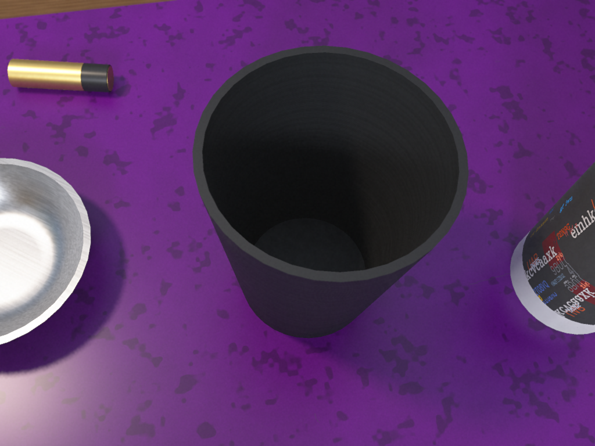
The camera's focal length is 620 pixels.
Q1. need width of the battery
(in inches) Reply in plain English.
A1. Measured across, the battery comes to 0.5 inches.

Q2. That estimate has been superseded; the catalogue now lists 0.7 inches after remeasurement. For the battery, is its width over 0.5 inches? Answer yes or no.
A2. yes

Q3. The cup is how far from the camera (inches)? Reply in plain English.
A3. The camera is separated from the cup by 13.9 inches.

